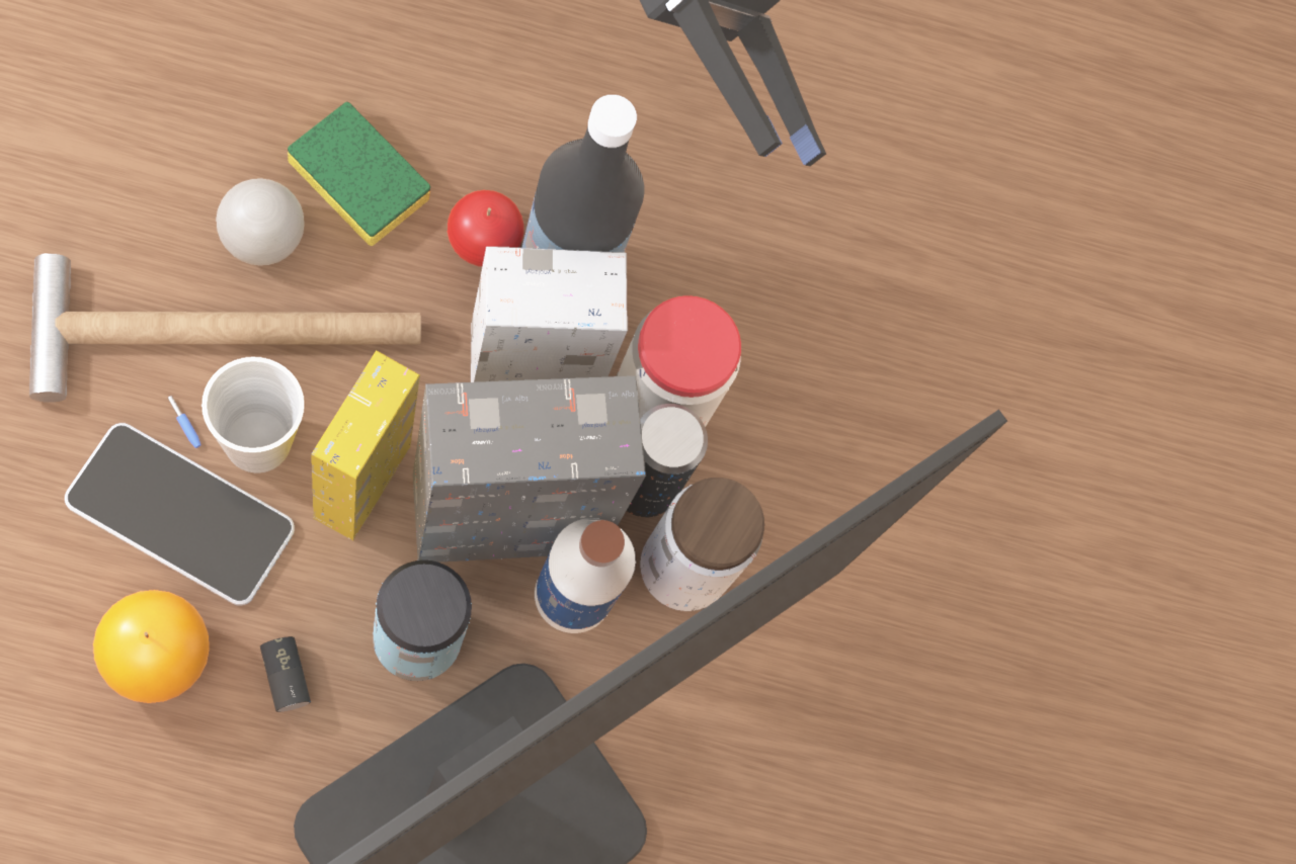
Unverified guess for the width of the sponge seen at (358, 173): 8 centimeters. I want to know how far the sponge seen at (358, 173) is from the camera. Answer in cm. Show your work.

Real size ~ 6.9 cm
Edges: (328, 202), (389, 143)
Apparent size = sqrt((389 - 328)**2 + (202 - 143)**2) = 85 px
Focal length ~ 1960 px
Distance = focal length * real size / apparent size = 1960 * 6.9 / 85 = 159.1 cm
